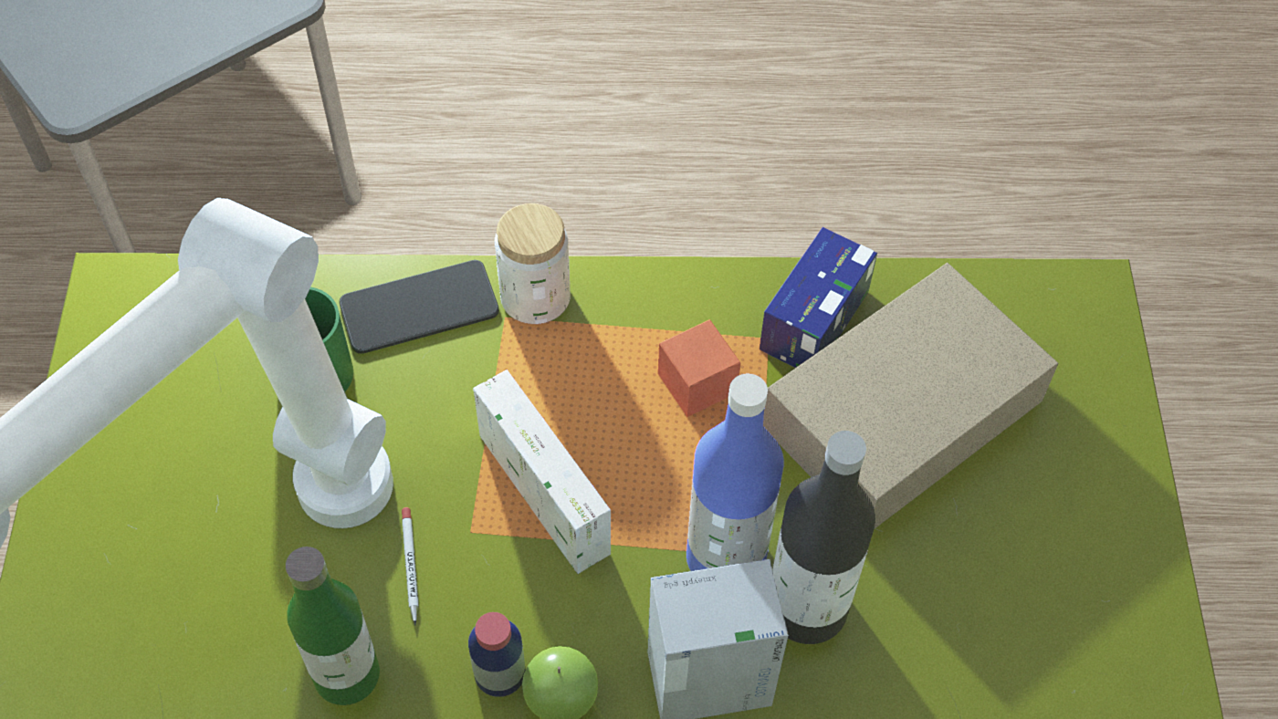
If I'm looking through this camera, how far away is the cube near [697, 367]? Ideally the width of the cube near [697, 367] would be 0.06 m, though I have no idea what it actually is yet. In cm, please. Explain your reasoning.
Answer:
Actual size ≈ 7.5 cm
Edges: (665, 384), (731, 351)
Size in the image = sqrt((731 - 665)^2 + (384 - 351)^2) = 74 px
Focal length ≈ 1600 px
Depth = focal length * actual size / size in the image = 1600 * 7.5 / 74 = 162.2 cm
